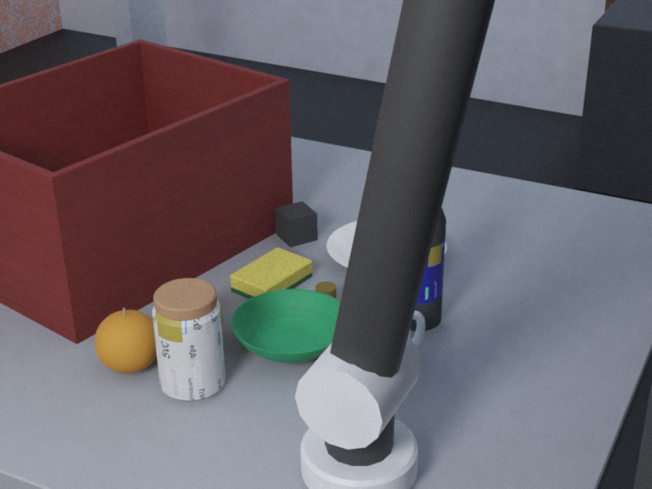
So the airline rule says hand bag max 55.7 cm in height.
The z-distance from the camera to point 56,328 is 125.9 cm.
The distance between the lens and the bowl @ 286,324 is 126.7 cm.
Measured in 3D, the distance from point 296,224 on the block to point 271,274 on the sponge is 12.5 cm.
